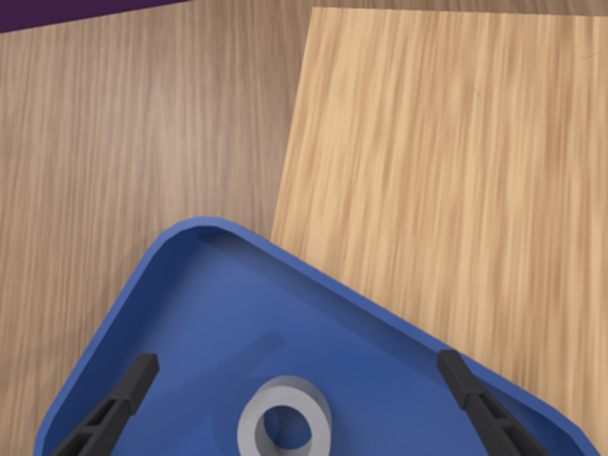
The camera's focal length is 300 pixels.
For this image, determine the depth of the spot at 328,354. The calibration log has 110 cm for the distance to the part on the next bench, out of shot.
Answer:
roughly 19 cm
